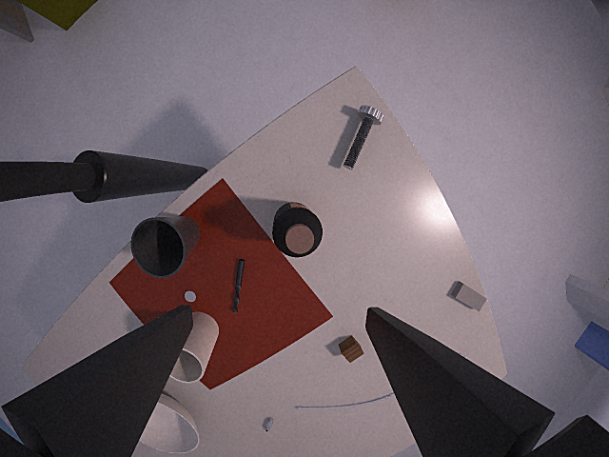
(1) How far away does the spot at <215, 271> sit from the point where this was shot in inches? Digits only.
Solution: 16
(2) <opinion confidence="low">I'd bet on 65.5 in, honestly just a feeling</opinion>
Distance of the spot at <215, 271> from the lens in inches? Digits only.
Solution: 16
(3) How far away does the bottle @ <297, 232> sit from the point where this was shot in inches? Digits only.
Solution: 11.1
